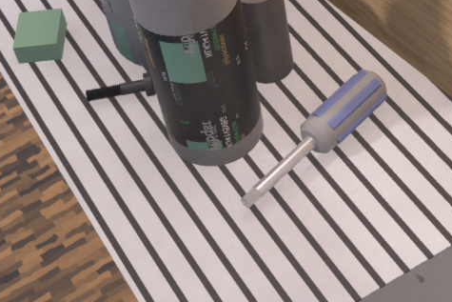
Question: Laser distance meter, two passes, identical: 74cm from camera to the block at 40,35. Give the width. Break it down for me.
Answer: Depth ≈ 74.0 cm (given)
Edges: (14, 38), (64, 33)
Size in the image = sqrt((64 - 14)^2 + (38 - 33)^2) = 50 px
Focal length ≈ 1100 px
Actual size = depth * size in the image / focal length = 74.0 * 50 / 1100 = 3.4 cm
